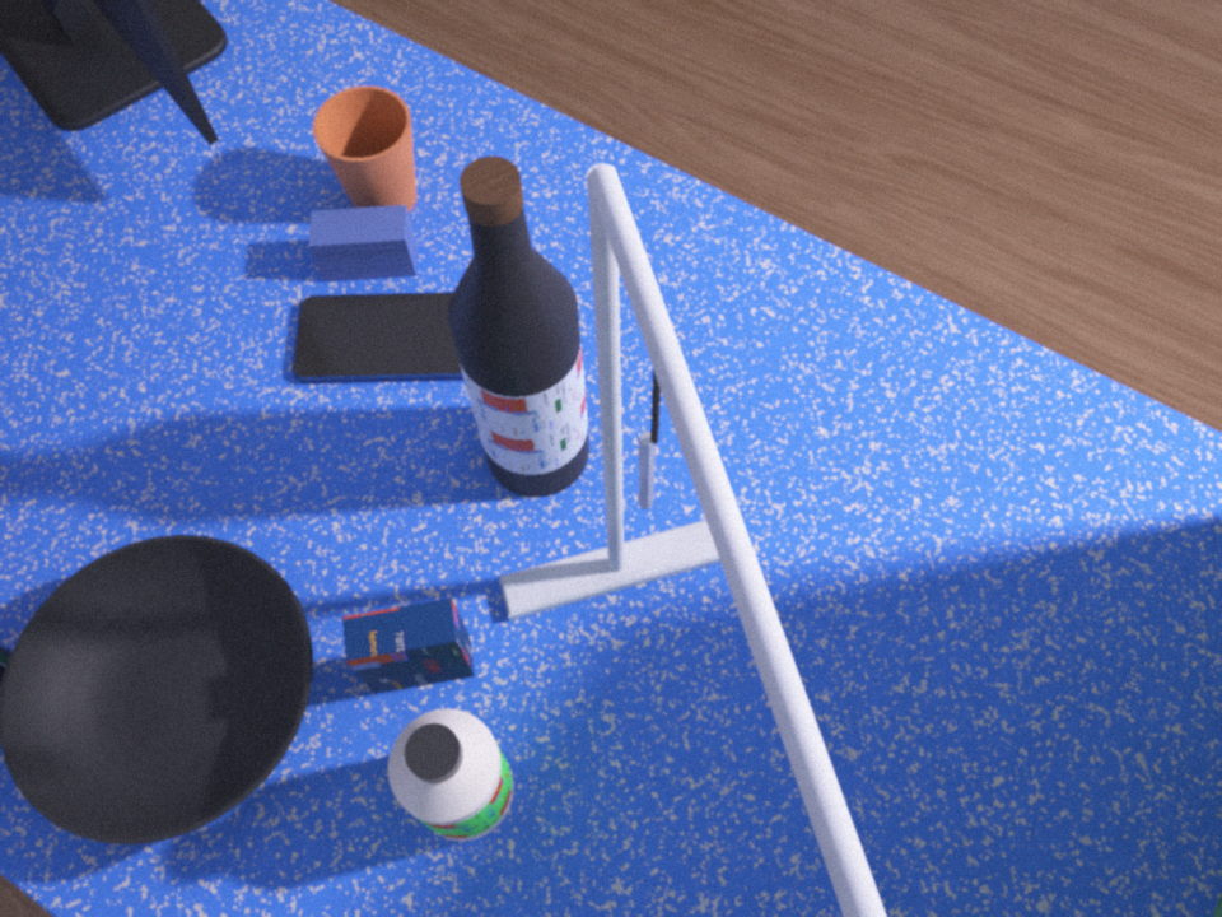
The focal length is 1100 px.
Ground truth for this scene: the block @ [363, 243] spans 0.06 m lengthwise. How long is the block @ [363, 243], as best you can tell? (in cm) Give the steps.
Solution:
Physical size ~ 6.0 cm (from the question)
There's nothing to calculate: the length is 6.0 cm.
